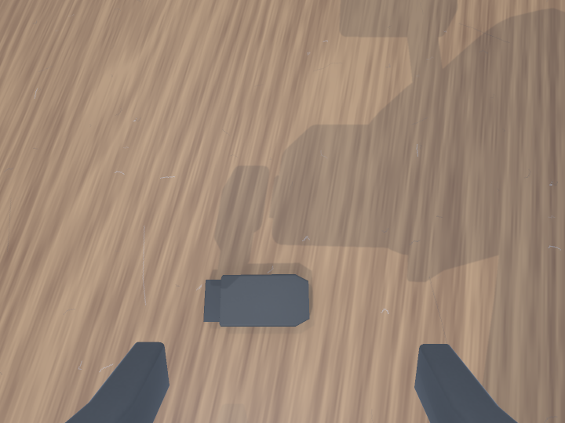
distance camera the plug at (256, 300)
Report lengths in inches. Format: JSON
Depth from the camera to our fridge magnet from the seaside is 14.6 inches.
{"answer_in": 6}
